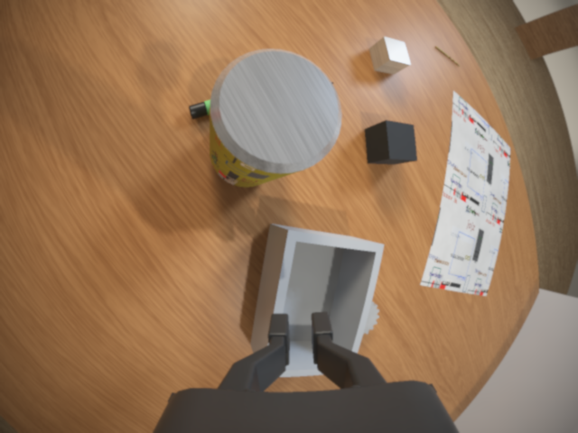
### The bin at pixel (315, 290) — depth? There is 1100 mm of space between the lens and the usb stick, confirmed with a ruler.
253 mm

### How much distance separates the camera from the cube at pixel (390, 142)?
229 mm

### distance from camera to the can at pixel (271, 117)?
110 mm

